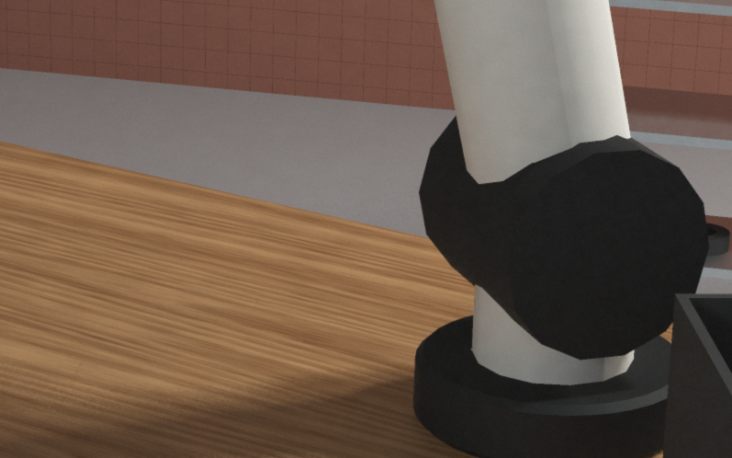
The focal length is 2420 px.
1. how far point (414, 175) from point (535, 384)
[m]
~2.8 m
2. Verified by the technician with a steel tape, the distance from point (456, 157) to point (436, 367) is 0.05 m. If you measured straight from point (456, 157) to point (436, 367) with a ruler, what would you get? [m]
No need to estimate: it's 0.05 m.
